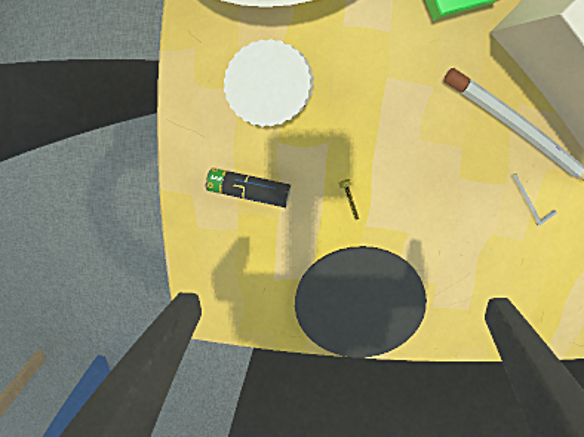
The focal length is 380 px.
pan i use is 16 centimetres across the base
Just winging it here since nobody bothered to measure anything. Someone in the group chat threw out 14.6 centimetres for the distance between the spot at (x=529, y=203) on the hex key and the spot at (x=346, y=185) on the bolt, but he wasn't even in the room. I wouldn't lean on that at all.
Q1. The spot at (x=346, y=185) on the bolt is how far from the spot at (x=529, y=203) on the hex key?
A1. Roughly 12 centimetres.

